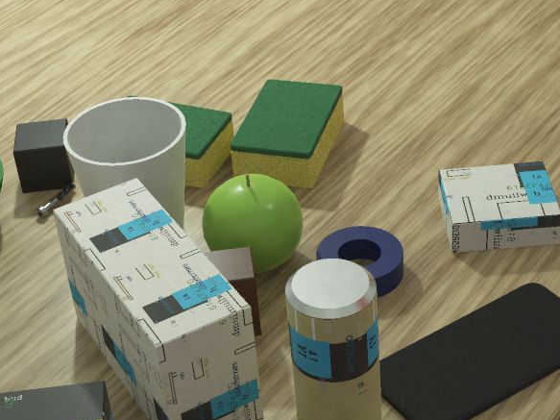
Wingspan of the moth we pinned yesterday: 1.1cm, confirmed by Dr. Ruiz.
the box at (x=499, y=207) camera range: 97cm.
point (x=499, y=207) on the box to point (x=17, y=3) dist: 63cm.
